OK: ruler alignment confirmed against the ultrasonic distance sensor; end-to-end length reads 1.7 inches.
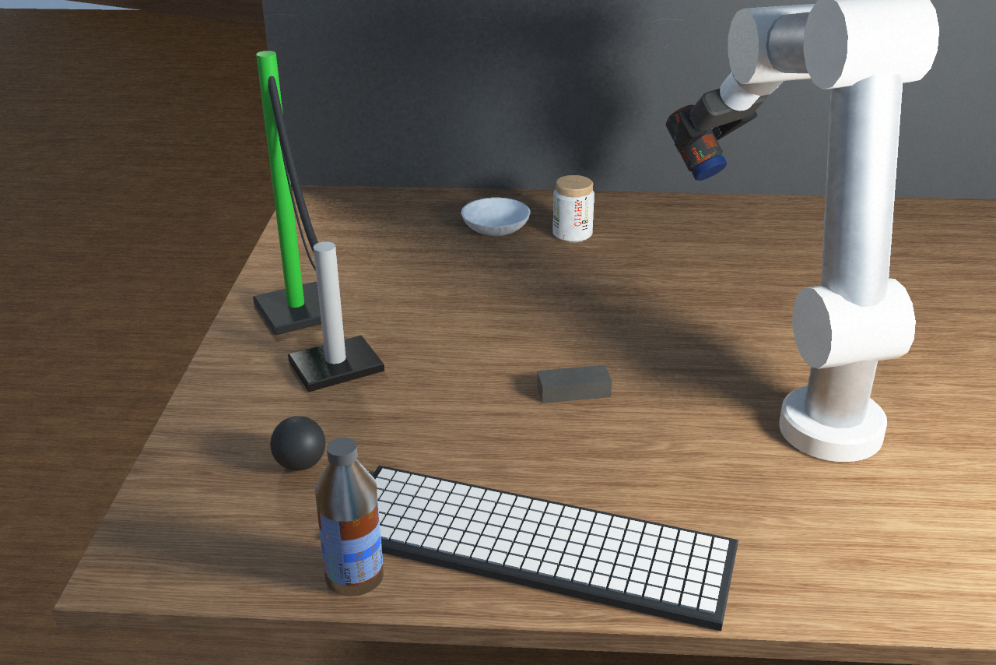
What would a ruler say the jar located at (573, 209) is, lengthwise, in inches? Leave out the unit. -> 4.5
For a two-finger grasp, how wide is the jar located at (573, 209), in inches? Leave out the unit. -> 2.6
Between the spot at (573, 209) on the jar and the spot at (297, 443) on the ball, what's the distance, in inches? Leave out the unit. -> 28.6
